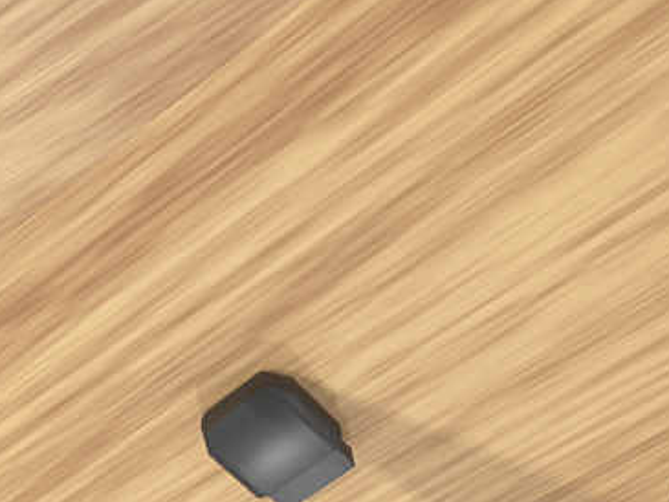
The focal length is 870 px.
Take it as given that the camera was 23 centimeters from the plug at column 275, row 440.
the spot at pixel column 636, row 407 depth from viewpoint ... 25 centimeters.
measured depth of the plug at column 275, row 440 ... 23 centimeters.
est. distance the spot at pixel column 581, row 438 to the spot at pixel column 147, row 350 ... 13 centimeters.
